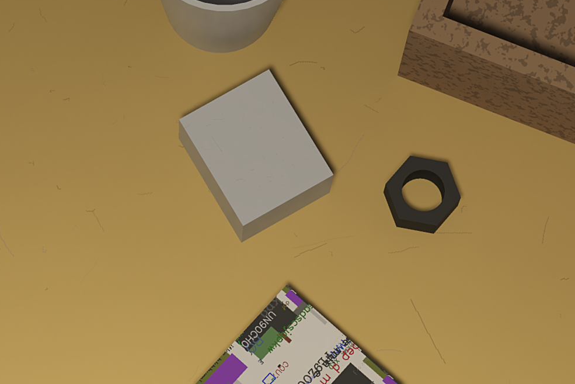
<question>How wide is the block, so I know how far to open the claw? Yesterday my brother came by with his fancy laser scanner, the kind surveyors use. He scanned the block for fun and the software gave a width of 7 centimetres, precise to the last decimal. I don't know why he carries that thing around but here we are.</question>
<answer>7 centimetres</answer>
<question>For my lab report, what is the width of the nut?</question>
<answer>about 5 centimetres</answer>
